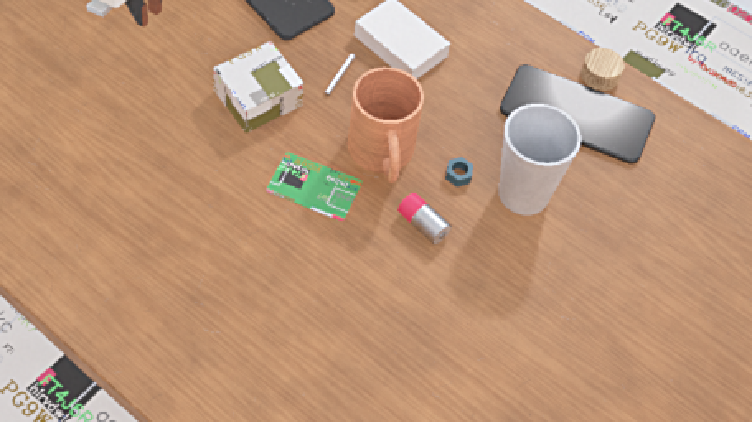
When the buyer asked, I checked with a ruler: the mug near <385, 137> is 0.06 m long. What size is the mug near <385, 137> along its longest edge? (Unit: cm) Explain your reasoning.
Physical size = 6.0 cm (your figure)
So the length is 6.0 cm.
